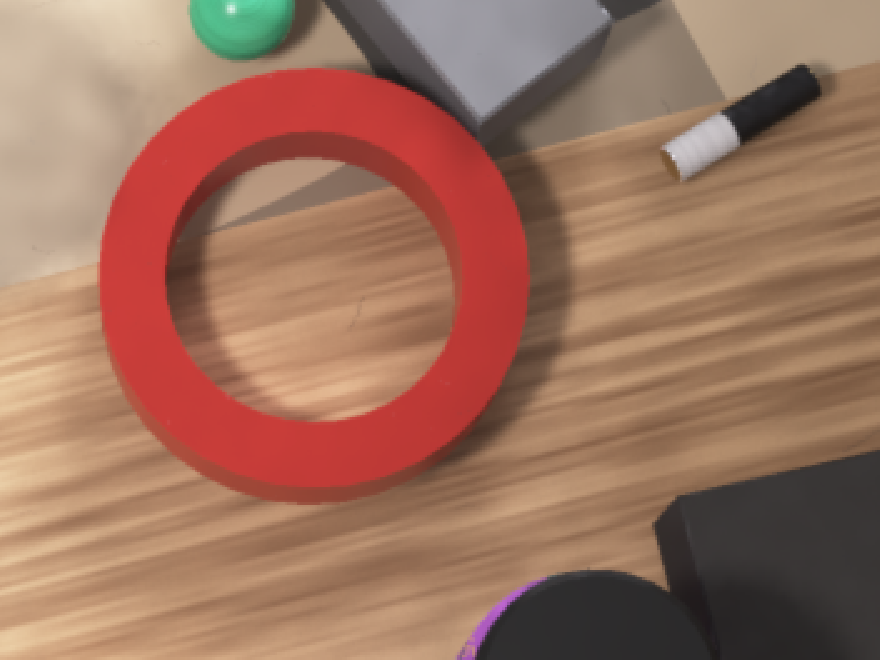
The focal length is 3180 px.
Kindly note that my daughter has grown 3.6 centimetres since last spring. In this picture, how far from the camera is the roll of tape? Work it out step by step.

Actual size ≈ 10.8 cm
Endpoints: (119, 194), (503, 377)
Apparent size = √((503 − 119)² + (377 − 194)²) = 425 px
Depth = focal length × actual size ÷ apparent size = 3180 × 10.8 ÷ 425 = 80.8 cm
